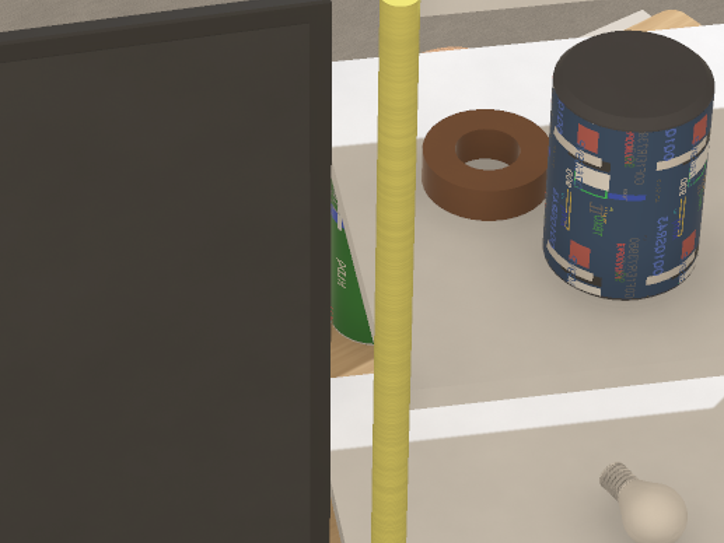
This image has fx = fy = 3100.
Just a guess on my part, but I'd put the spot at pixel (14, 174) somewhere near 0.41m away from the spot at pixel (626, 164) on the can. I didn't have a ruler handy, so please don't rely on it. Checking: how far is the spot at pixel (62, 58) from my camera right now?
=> 1.174m
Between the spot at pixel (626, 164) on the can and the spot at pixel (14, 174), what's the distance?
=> 0.325m
